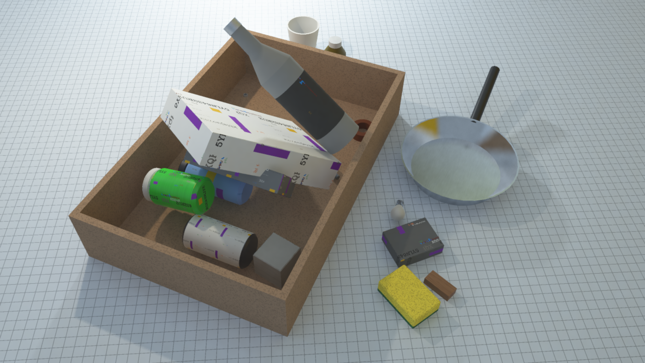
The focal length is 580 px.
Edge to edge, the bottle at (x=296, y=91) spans 7.3 cm.
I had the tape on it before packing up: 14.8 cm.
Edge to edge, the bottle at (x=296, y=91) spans 14.8 cm.
